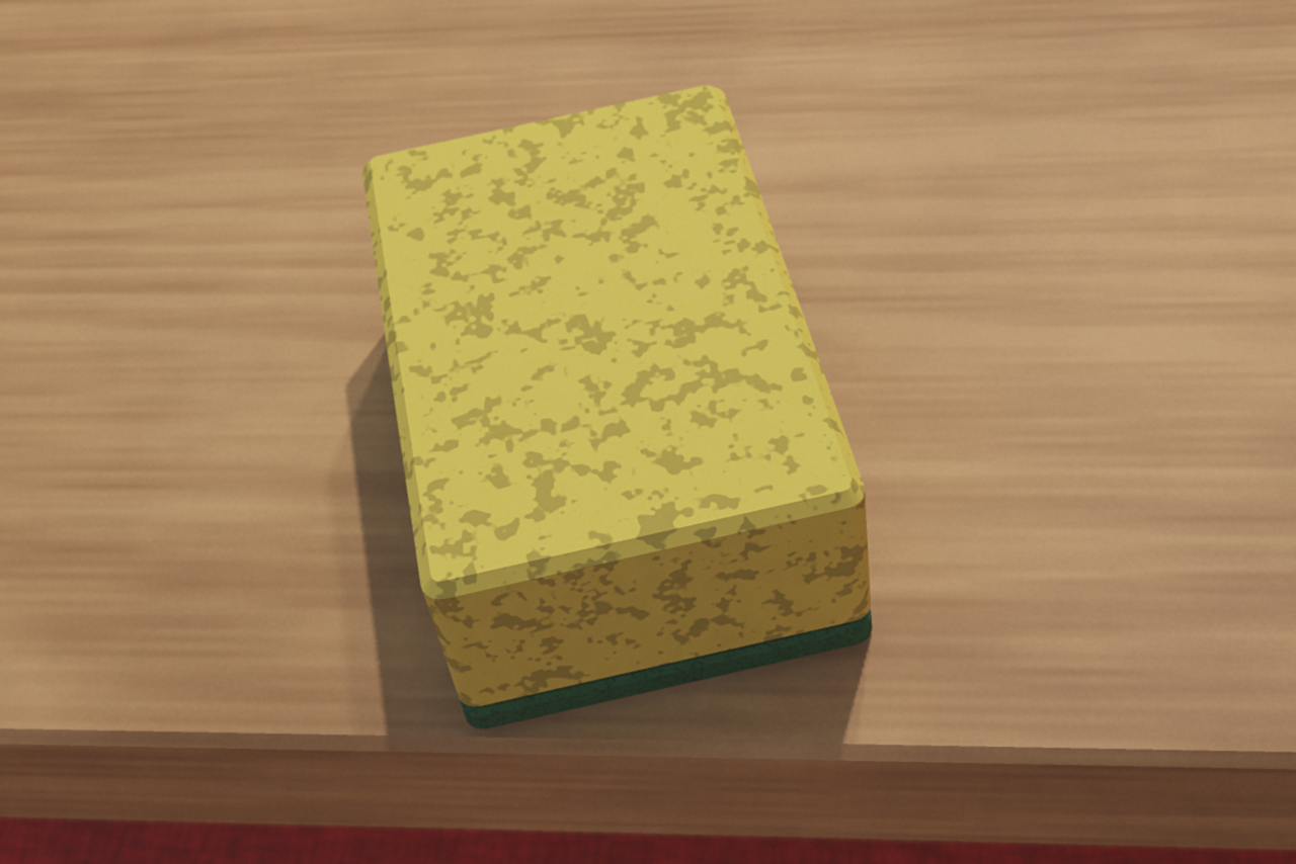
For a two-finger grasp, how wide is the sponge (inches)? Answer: 2.8 inches
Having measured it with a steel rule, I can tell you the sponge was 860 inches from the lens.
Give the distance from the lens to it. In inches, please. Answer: It looks closer to 12.8 inches, so I'd double-check that 860 inches.
